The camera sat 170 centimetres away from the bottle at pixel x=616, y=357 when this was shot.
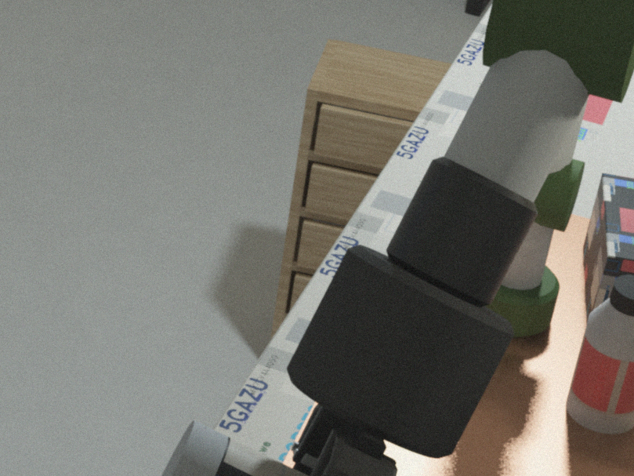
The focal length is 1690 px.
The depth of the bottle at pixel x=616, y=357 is 170 centimetres.
